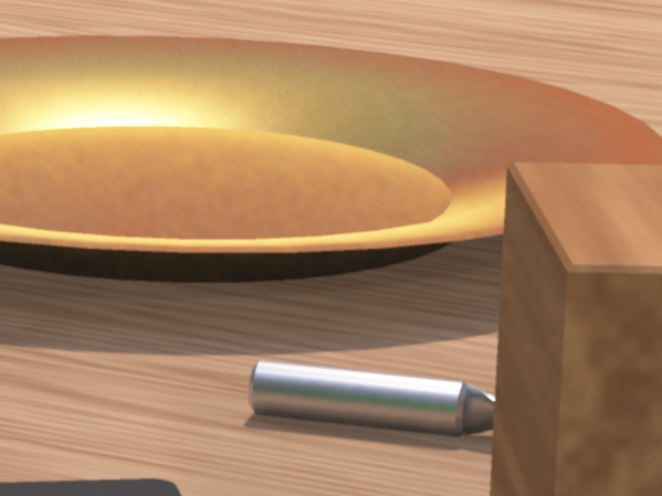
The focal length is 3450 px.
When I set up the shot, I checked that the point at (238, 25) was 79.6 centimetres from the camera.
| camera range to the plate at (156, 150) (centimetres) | 64.7 |
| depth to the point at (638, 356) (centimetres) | 38.5 |
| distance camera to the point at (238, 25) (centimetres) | 79.6 |
